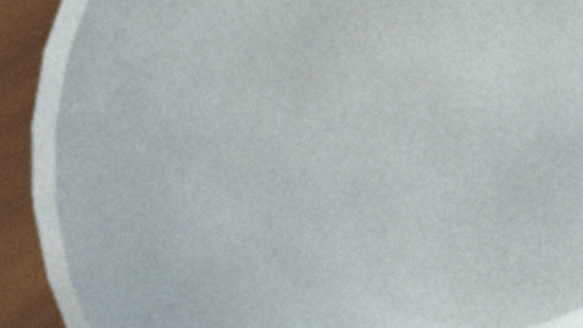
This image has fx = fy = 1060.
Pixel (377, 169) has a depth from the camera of 0.169 m.
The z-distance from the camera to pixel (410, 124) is 0.166 m.
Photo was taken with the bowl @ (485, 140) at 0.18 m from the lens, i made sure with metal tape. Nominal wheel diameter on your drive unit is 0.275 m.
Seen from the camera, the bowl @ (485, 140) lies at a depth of 0.18 m.
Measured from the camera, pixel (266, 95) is 0.182 m away.
